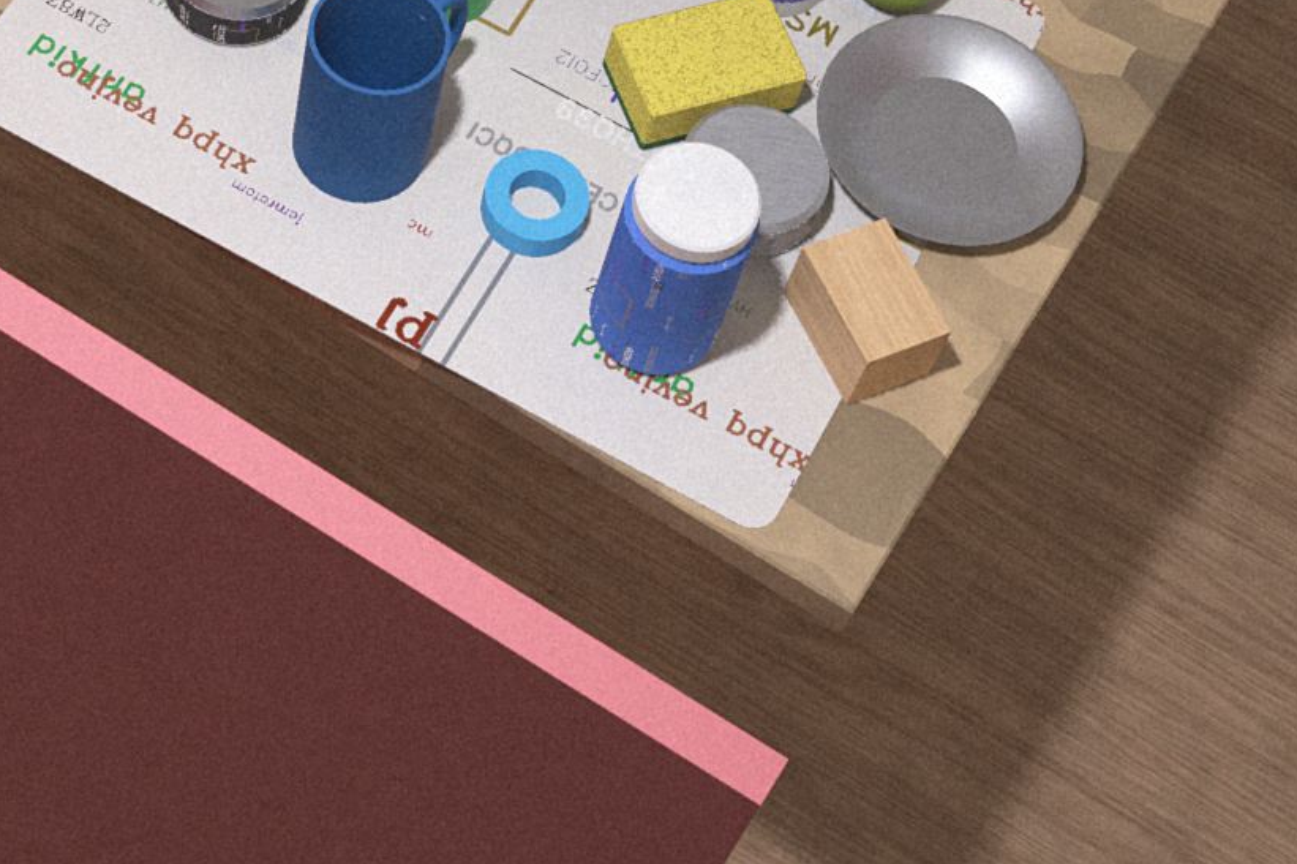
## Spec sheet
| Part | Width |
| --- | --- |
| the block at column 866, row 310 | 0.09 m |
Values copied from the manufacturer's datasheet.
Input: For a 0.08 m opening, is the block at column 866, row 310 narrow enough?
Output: no
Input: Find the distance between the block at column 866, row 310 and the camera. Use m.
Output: ~2.19 m
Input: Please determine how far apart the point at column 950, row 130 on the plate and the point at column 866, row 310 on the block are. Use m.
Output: ~0.22 m
